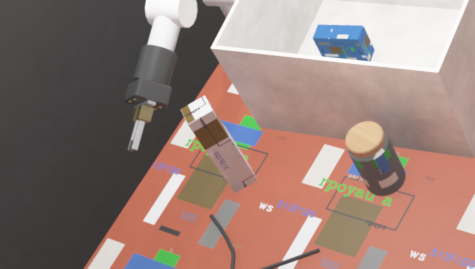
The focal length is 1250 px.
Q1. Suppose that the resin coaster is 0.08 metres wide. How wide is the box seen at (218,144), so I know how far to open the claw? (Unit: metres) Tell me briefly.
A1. I'd put it at 0.05 metres.

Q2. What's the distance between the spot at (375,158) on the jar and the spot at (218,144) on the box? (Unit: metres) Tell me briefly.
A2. About 0.27 metres apart.

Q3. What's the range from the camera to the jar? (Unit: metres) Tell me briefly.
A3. About 1.92 metres from the camera.

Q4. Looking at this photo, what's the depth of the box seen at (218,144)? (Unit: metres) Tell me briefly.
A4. Around 2.03 metres.

